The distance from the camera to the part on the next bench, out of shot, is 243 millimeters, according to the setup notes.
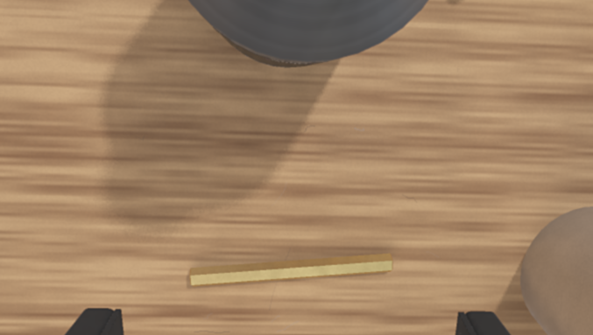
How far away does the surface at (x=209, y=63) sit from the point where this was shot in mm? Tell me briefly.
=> The camera is 205 millimeters from the surface at (x=209, y=63).
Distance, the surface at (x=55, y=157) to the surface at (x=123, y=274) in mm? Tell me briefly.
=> roughly 52 millimeters
